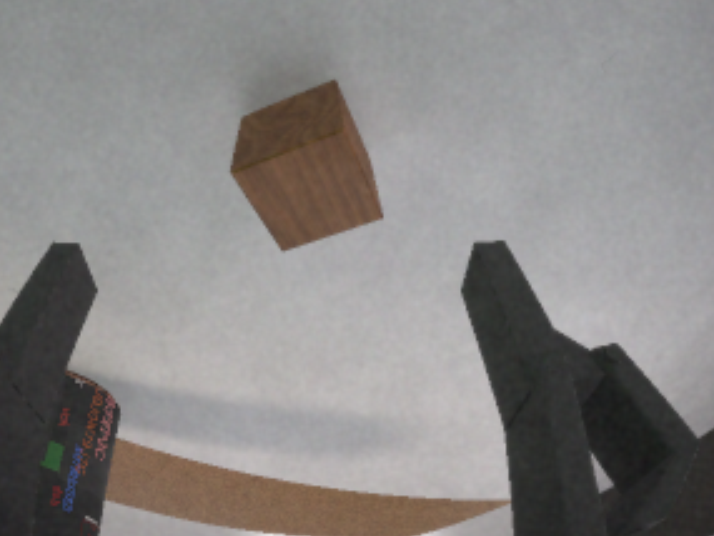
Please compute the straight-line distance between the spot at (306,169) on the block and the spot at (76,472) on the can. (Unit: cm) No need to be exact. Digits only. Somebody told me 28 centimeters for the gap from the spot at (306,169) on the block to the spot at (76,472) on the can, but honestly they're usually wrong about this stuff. 21
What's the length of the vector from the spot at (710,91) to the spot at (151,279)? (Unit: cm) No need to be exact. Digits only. 24
